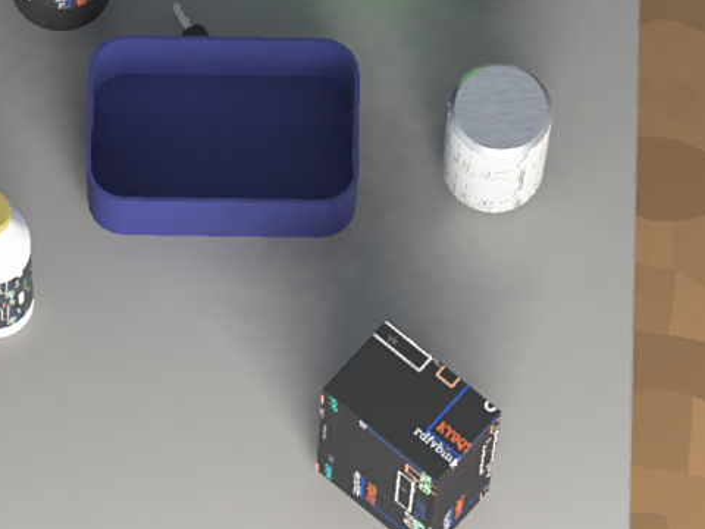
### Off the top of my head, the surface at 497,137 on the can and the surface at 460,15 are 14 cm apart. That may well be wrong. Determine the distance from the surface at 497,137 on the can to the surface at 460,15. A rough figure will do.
18 cm.

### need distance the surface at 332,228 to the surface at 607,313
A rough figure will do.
21 cm.

